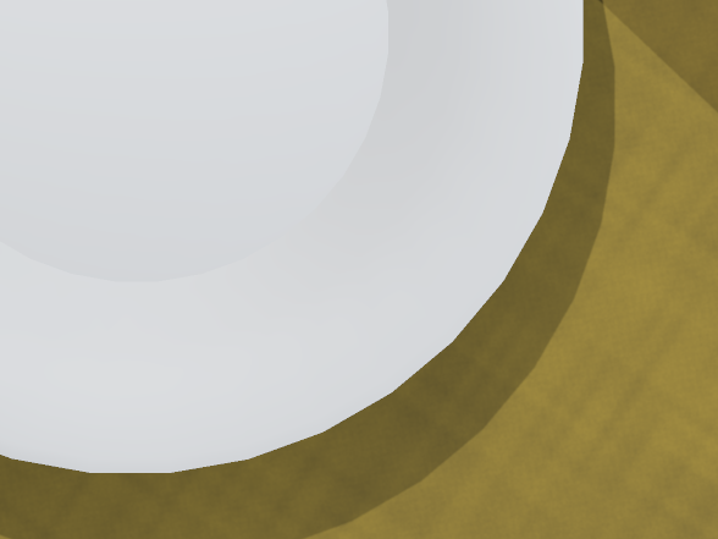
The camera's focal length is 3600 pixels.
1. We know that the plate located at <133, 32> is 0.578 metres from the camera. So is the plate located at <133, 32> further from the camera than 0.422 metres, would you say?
Yes
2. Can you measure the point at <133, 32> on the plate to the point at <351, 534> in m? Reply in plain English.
The point at <133, 32> on the plate and the point at <351, 534> are 0.088 metres apart.
